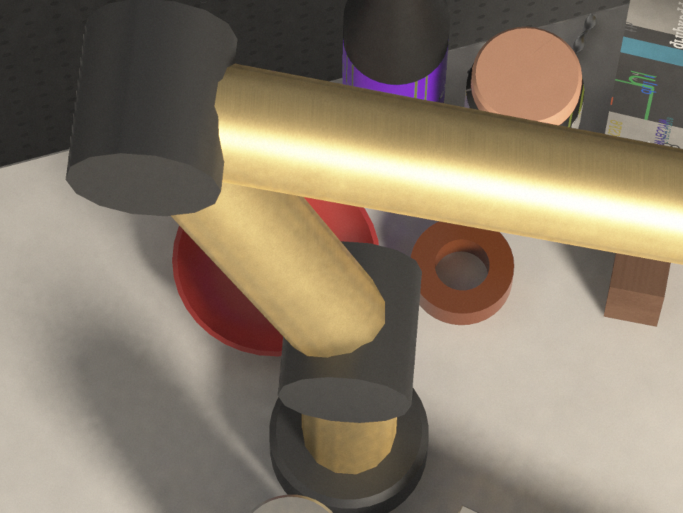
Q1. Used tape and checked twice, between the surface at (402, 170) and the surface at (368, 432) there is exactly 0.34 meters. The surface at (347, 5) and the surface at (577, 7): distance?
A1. 0.87 meters

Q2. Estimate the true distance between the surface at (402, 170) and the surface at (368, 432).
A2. 0.34 meters

